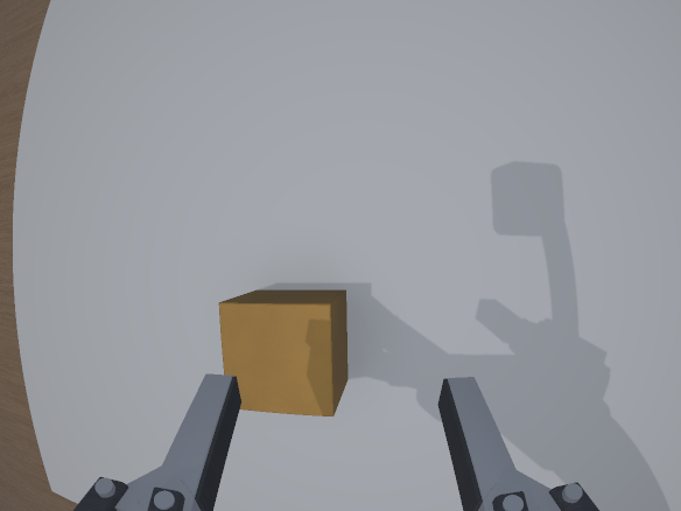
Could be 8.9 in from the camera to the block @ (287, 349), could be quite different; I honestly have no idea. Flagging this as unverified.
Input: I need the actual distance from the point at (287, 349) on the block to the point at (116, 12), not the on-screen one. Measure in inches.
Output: Approx. 11.5 in
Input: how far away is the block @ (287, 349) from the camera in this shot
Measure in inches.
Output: Approx. 6.6 in
